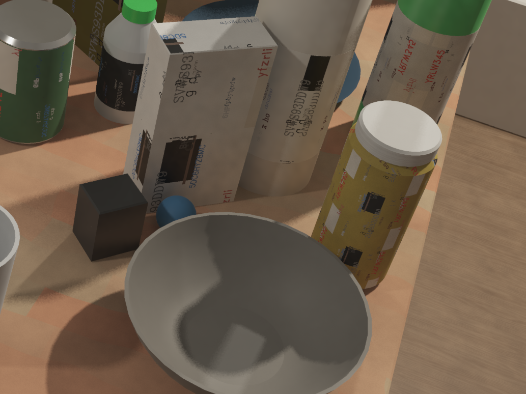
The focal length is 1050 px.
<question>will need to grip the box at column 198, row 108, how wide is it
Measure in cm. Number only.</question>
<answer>10</answer>
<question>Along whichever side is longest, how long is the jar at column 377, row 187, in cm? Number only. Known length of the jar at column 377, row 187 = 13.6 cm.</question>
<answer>13.6</answer>
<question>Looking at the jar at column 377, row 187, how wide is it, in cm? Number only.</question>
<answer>6.9</answer>
